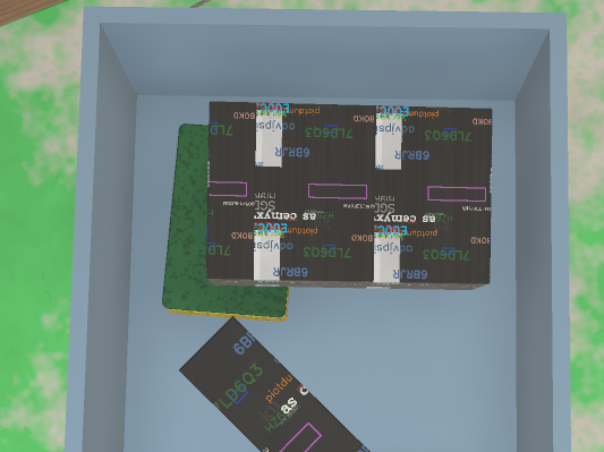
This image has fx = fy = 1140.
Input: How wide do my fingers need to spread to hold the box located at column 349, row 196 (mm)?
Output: 101
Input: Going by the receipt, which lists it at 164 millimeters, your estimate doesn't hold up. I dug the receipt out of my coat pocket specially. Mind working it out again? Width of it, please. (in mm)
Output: 164
